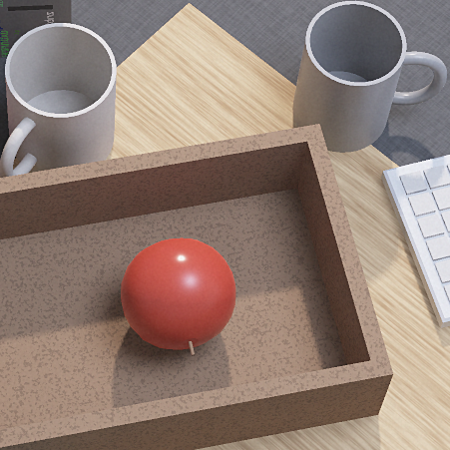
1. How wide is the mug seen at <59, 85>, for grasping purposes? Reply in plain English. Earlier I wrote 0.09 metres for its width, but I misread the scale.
The width across the mug seen at <59, 85> works out to 0.08 metres.
